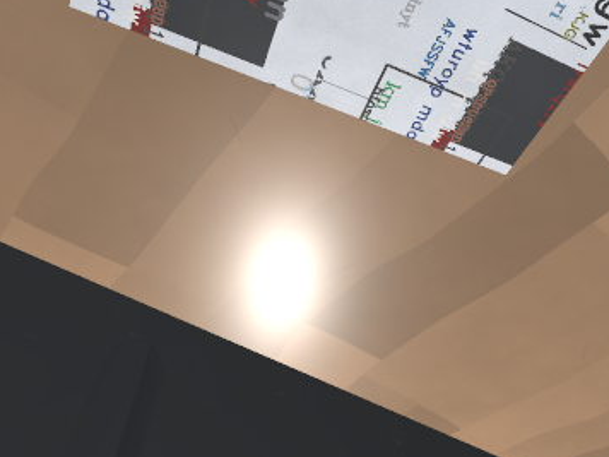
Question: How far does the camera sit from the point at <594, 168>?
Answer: 10.4 in.

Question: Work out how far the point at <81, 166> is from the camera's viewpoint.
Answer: Close to 11.6 in.

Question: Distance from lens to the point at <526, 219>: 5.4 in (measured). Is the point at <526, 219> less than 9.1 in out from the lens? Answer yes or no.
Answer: Yes

